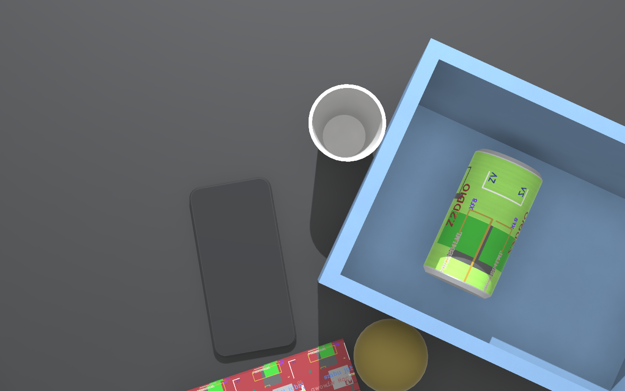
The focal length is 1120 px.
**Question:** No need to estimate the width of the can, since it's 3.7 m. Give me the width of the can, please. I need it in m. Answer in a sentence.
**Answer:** That 3.7 m doesn't fit this picture. I'd estimate 0.065 m.

